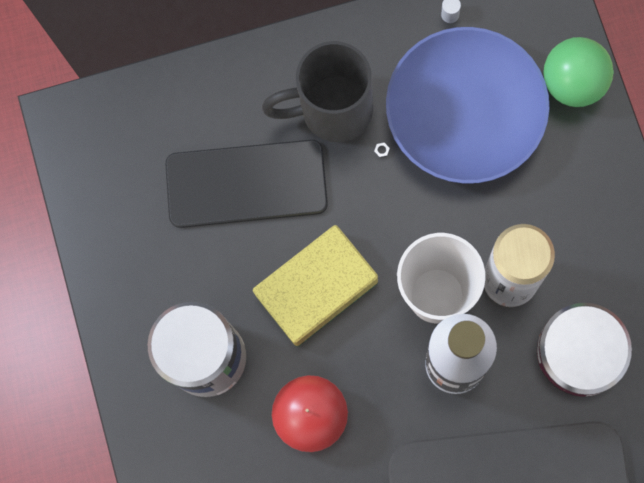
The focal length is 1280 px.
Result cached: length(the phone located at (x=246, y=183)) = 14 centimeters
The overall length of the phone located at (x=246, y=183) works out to 14 centimeters.
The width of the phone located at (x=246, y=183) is 6.8 centimeters.
